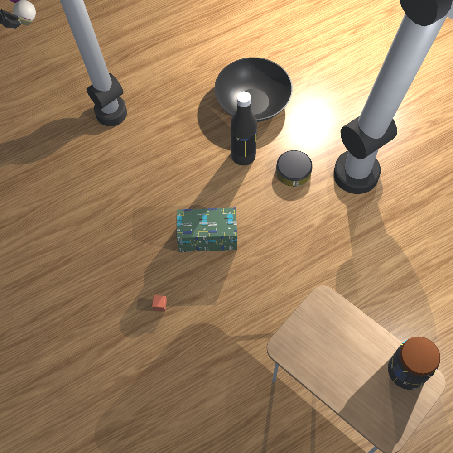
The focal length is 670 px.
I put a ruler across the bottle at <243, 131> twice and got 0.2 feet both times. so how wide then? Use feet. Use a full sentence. The width across the bottle at <243, 131> works out to 0.2 feet.
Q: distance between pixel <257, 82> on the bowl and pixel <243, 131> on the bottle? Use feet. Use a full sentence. Measured in 3D, the distance from pixel <257, 82> on the bowl to pixel <243, 131> on the bottle is 1 foot.
